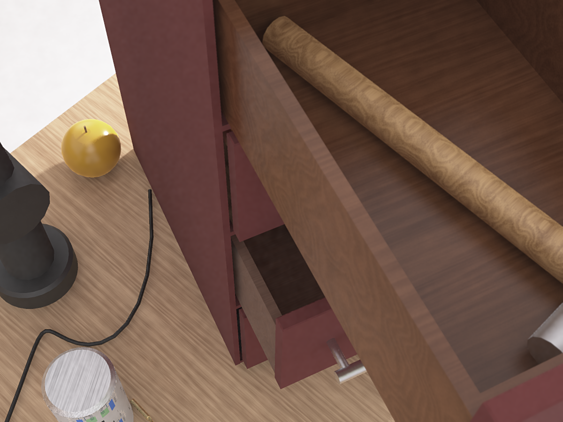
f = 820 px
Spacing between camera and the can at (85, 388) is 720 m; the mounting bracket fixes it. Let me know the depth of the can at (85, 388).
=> About 725 mm, going by the photo. Is 720 m a typo?
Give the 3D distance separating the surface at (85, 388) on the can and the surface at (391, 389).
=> 397 mm
